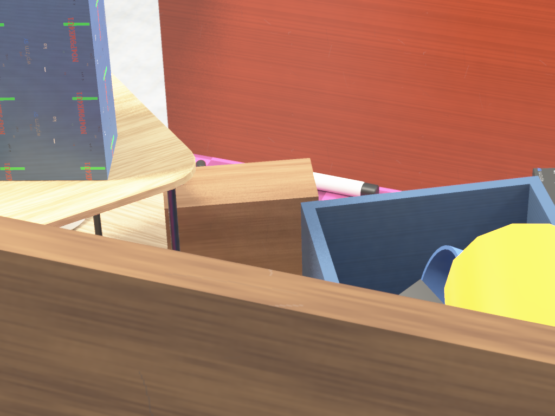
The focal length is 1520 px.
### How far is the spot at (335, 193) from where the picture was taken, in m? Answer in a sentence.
The camera is separated from the spot at (335, 193) by 1.46 metres.

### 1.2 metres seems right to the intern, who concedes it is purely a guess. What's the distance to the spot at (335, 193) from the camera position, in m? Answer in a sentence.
The spot at (335, 193) has a depth from the camera of 1.46 metres.

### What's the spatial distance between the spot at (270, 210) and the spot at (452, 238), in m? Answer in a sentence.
The segment joining the spot at (270, 210) and the spot at (452, 238) has a length of 0.16 metres.

